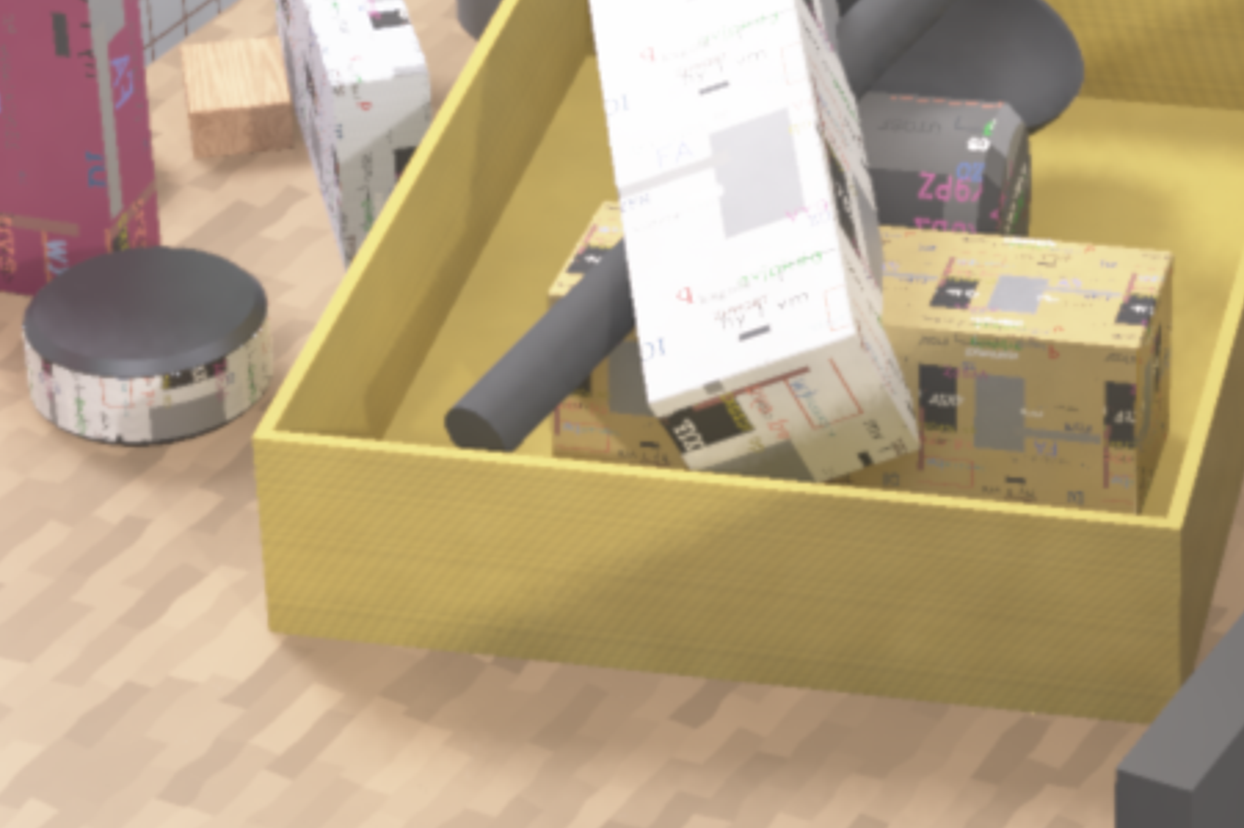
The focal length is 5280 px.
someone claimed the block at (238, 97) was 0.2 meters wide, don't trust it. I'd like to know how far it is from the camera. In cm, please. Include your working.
True size ≈ 3.7 cm
Edge pixels: (188, 102), (287, 92)
Size in the image = √((287 − 188)² + (102 − 92)²) = 100 px
Distance from the camera = focal length × true size ÷ size in the image = 5280 × 3.7 ÷ 100 = 195.4 cm
